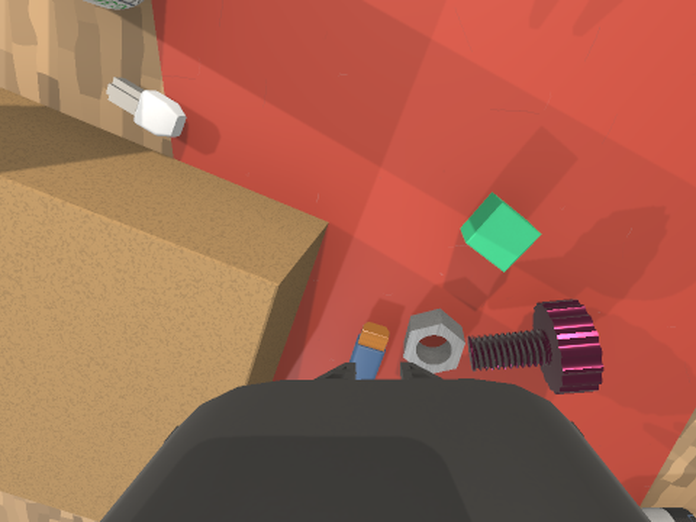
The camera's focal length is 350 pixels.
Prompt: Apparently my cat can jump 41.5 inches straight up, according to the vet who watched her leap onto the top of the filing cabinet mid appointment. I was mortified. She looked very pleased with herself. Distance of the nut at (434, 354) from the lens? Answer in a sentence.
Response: Relative to the camera, the nut at (434, 354) sits at a depth of 8.3 inches.

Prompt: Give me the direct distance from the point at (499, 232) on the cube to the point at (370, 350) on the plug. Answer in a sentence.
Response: Between the point at (499, 232) on the cube and the point at (370, 350) on the plug, the distance is 4 inches.

